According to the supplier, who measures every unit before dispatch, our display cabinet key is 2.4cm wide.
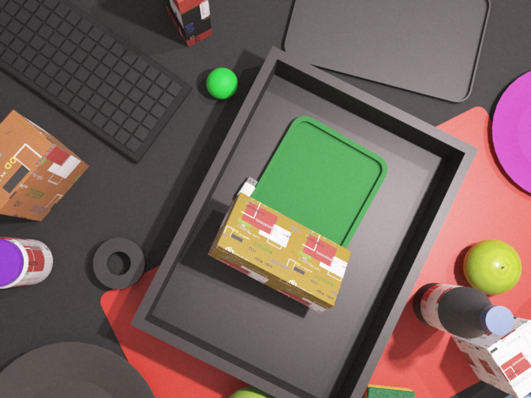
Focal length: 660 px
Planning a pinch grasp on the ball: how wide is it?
~4.1cm

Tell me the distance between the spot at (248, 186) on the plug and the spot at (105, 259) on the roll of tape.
~21.5cm

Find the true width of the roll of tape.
~7.1cm

